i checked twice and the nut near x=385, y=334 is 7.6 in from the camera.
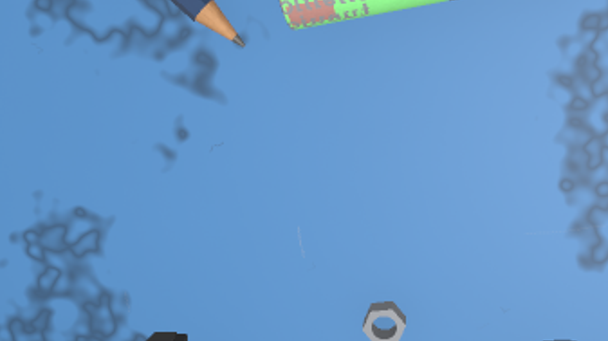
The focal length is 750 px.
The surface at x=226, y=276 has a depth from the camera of 7.8 in.
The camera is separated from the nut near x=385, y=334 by 7.6 in.
